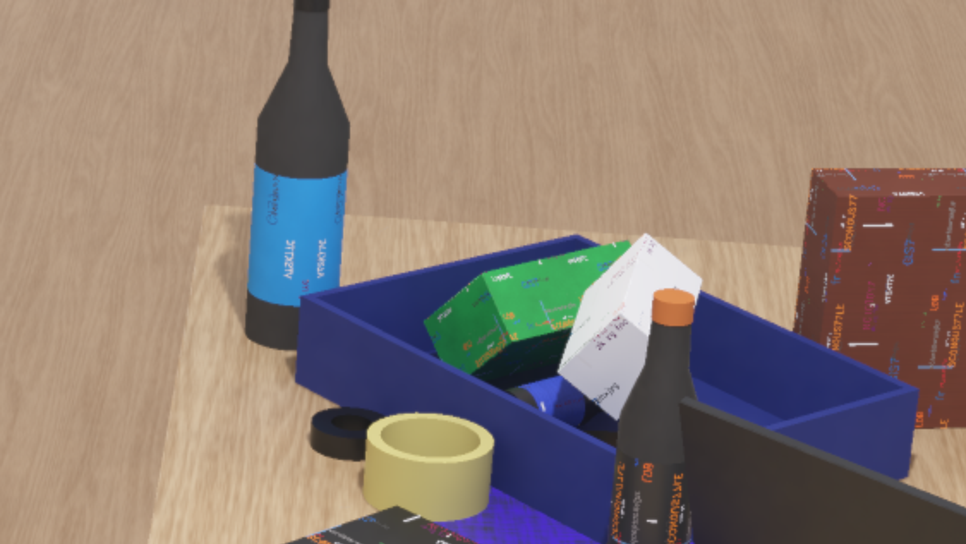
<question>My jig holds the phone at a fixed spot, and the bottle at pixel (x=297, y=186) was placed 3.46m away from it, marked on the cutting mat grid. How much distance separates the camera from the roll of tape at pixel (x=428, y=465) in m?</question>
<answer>3.18m from the camera.</answer>
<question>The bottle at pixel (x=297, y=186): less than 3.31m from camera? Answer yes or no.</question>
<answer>no</answer>
